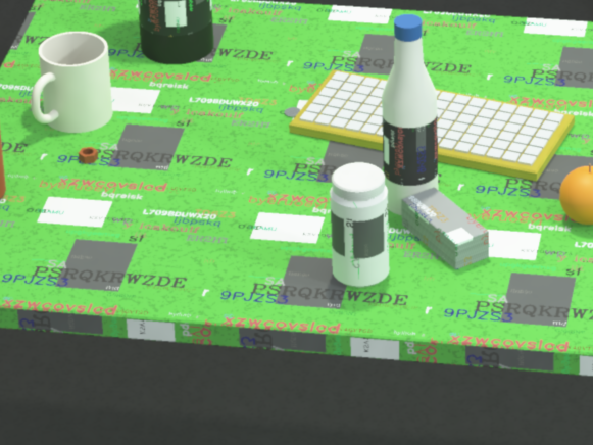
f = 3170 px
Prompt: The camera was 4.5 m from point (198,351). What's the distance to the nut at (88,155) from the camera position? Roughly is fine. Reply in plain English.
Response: 3.6 m from the camera.

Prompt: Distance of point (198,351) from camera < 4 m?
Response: No

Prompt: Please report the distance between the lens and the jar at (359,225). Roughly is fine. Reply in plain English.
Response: That's 3.3 m.

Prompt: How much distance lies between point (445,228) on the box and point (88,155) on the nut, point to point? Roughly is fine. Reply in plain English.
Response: Straight line: 0.4 m.

